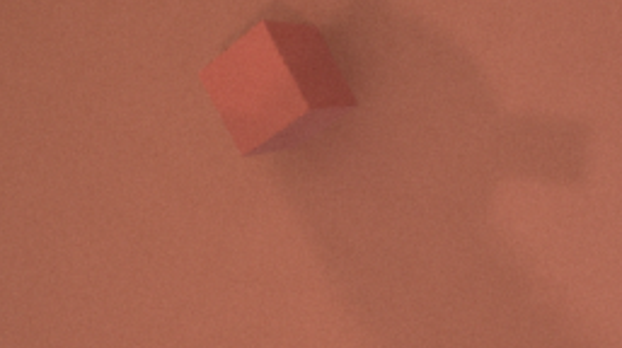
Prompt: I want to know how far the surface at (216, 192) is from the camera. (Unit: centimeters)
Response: About 28 cm

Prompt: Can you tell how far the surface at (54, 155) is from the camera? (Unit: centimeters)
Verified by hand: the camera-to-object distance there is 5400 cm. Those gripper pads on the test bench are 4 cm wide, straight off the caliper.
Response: That 5400 cm doesn't fit this picture. I'd estimate 34 cm.

